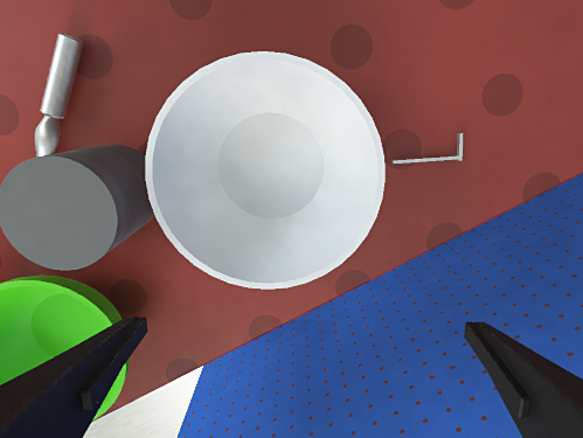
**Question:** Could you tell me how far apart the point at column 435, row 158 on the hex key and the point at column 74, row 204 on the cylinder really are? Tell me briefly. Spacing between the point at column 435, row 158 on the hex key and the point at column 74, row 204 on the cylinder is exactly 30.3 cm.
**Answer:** 30.3 cm, going by the figure you gave.

